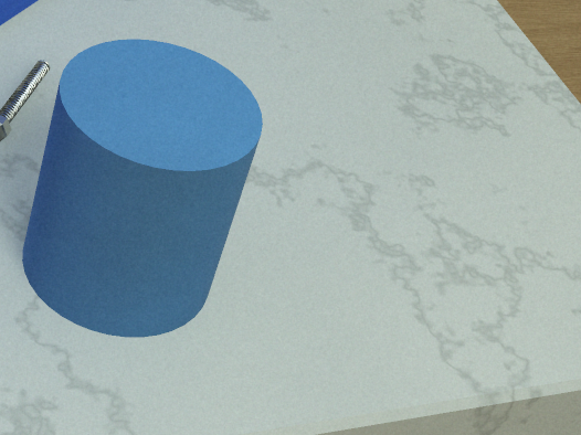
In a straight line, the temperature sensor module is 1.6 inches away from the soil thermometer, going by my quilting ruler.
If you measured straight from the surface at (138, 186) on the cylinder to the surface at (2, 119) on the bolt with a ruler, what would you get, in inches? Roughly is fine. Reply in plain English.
They're about 3 inches apart.
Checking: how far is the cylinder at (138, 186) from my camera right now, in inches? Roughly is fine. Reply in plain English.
Depth: 14 inches.
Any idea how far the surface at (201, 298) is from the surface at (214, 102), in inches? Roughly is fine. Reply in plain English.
Looks like 2 inches.
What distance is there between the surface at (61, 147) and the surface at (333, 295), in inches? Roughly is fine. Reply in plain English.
Approximately 3 inches.
